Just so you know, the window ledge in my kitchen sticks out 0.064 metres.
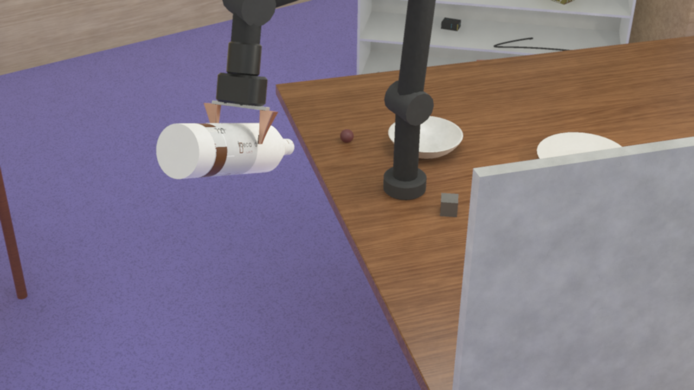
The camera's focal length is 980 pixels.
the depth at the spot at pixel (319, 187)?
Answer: 3.15 metres
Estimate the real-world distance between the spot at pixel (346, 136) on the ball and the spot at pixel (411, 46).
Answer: 0.37 metres
